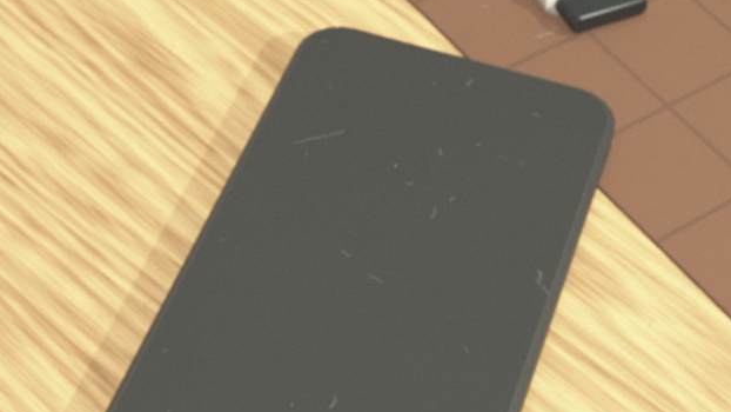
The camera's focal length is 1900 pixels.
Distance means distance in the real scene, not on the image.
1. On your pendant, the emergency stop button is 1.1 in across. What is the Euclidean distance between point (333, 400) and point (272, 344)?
0.7 in
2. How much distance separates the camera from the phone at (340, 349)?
15.2 in
